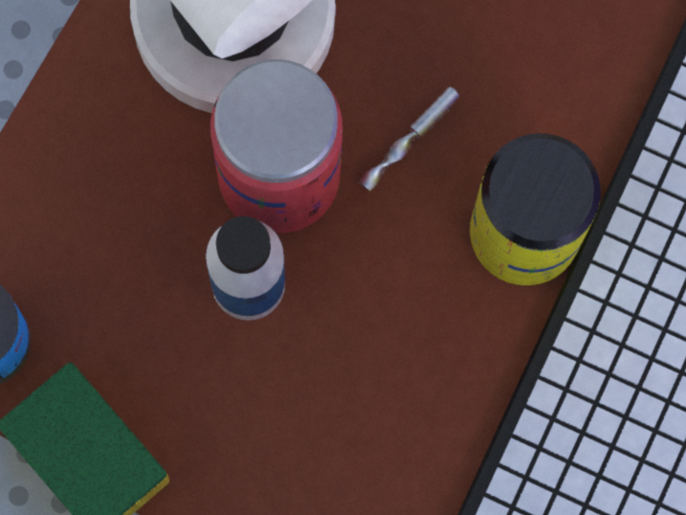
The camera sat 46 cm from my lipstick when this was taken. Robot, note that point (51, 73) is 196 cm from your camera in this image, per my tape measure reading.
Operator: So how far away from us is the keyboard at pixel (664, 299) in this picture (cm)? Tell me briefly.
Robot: The distance between the lens and the keyboard at pixel (664, 299) is 191 cm.
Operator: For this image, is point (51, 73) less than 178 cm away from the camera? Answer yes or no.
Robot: no
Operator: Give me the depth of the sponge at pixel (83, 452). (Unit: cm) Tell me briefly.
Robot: In camera coordinates, the sponge at pixel (83, 452) has a depth of 186 cm.
